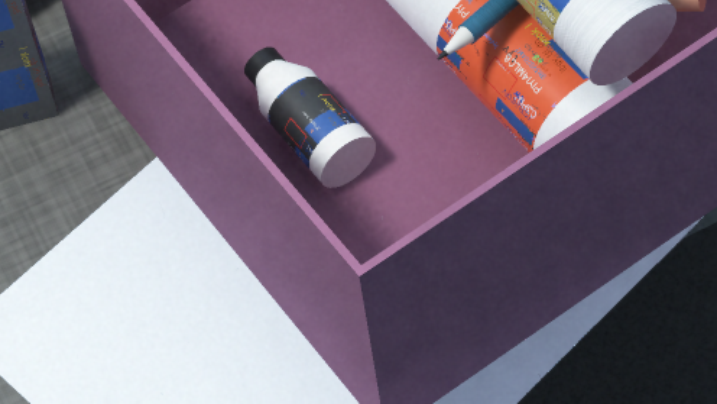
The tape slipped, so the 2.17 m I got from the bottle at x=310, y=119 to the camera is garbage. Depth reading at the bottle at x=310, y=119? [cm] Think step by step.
Real size ≈ 4.8 cm
Opposite edges: (282, 135), (331, 93)
Size in the image = √((331 - 282)² + (135 - 93)²) = 65 px
Focal length ≈ 2470 px
Distance = focal length × real size / size in the image = 2470 × 4.8 / 65 = 182.4 cm
